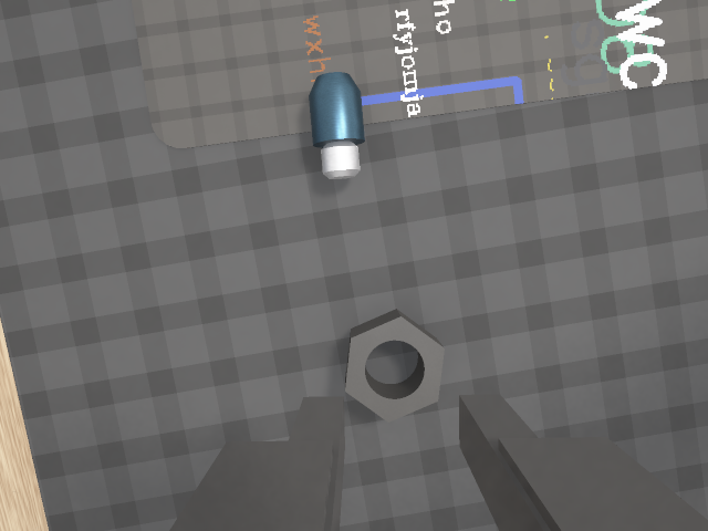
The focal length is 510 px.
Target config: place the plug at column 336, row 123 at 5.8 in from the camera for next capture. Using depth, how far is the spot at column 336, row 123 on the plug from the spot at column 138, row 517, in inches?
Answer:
Roughly 7.7 in in a straight line.
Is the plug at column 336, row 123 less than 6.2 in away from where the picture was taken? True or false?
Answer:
False
